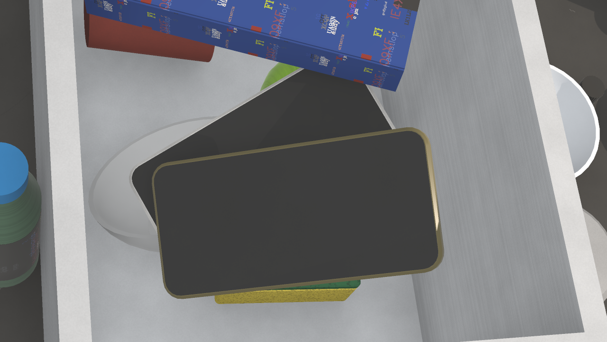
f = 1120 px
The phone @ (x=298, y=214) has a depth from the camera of 60.2 centimetres.
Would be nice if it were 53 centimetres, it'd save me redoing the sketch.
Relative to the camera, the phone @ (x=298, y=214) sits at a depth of 60.2 centimetres.
